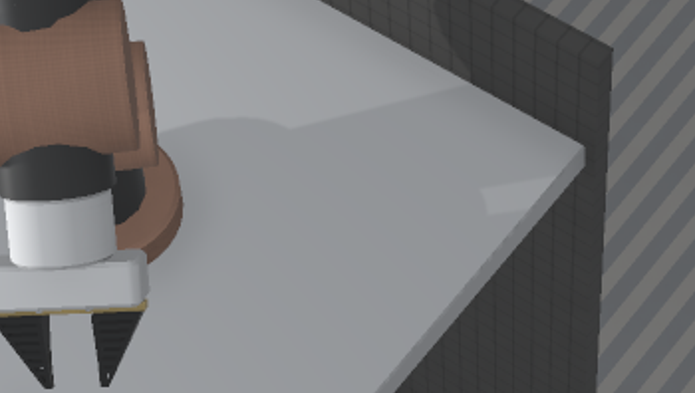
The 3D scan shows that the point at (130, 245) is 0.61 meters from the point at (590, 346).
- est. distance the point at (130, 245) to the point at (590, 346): 0.61 meters
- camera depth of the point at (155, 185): 2.63 meters
